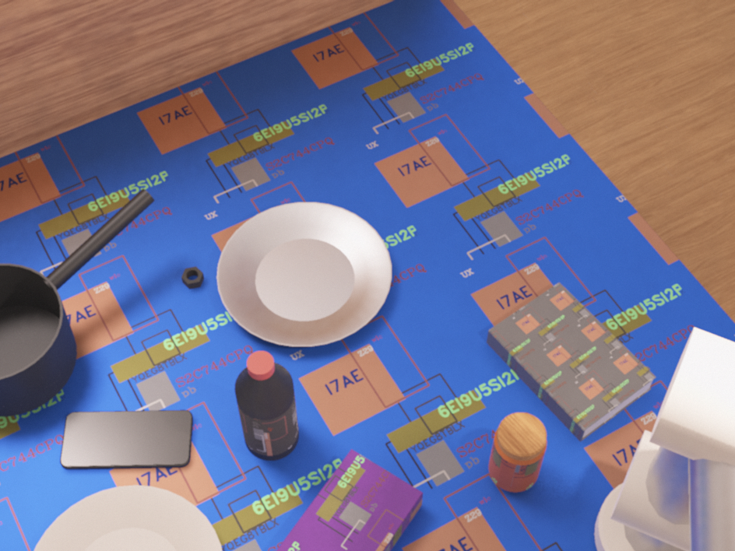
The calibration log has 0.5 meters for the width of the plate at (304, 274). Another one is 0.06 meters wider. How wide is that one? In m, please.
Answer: 0.56 meters
